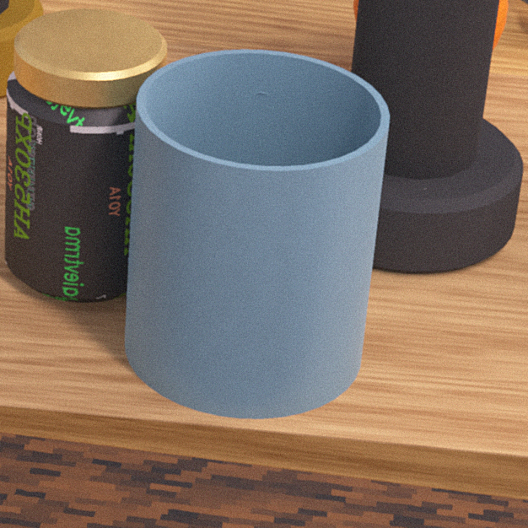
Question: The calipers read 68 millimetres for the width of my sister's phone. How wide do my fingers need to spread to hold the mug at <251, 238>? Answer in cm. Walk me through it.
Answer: Depth ≈ 77.4 cm
Edge pixels: (130, 220), (374, 247)
Apparent size = √((374 − 130)² + (247 − 220)²) = 245 px
Focal length ≈ 2170 px
Real size = depth × apparent size ÷ focal length = 77.4 × 245 ÷ 2170 = 8.7 cm
